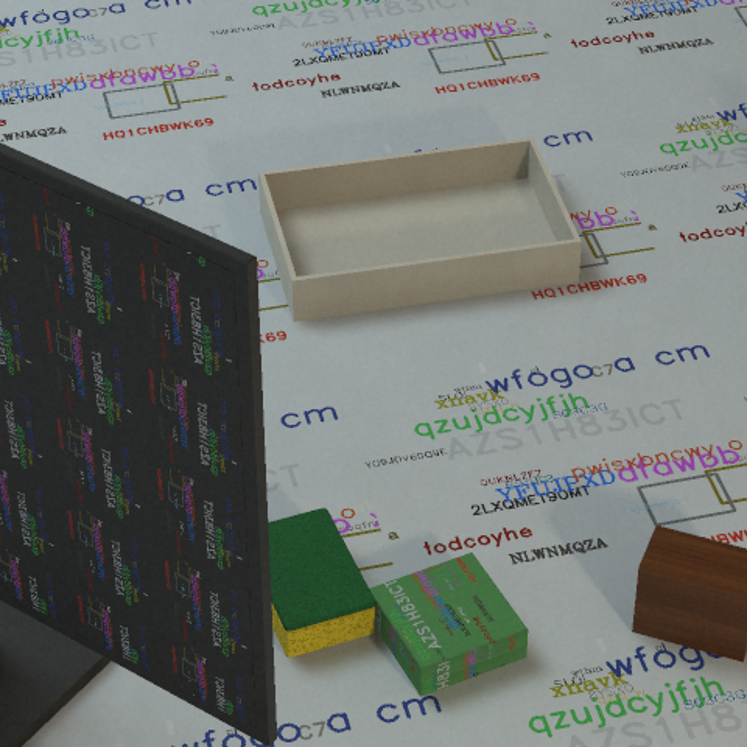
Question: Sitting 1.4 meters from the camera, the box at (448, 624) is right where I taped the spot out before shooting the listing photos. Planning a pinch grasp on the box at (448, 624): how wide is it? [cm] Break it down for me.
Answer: Distance ≈ 140.0 cm (as stated)
Endpoints: (387, 645), (506, 600)
Size in the image = √((506 - 387)² + (645 - 600)²) = 127 px
Focal length ≈ 2400 px
True size = distance × size in the image / focal length = 140.0 × 127 / 2400 = 7.4 cm
